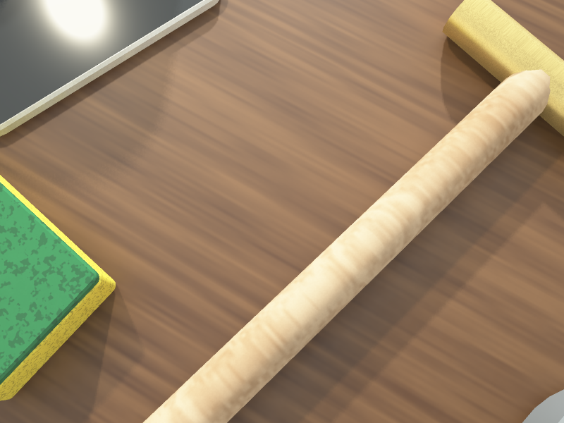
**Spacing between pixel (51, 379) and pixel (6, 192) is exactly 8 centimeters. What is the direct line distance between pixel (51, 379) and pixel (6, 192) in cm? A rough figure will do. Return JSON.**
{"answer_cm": 8}

